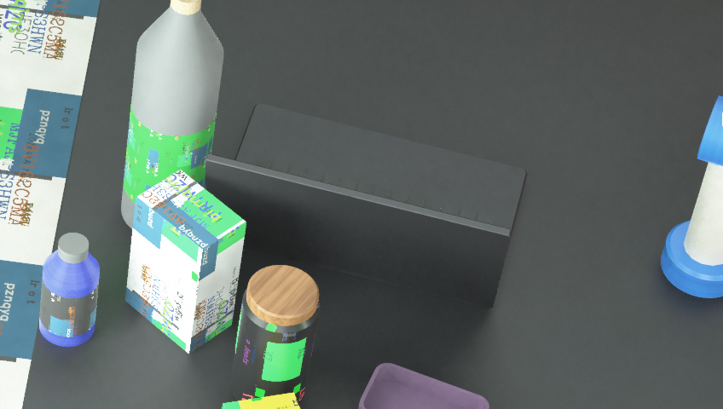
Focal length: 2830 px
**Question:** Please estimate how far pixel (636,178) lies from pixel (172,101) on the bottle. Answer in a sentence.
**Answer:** The 3D distance between pixel (172,101) on the bottle and pixel (636,178) comes to 0.58 meters.

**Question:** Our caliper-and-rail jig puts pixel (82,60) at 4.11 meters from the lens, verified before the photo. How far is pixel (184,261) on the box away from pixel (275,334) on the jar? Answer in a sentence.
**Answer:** The 3D distance between pixel (184,261) on the box and pixel (275,334) on the jar comes to 0.13 meters.

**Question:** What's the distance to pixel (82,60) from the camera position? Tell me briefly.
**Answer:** Measured from the camera, pixel (82,60) is 4.11 meters away.

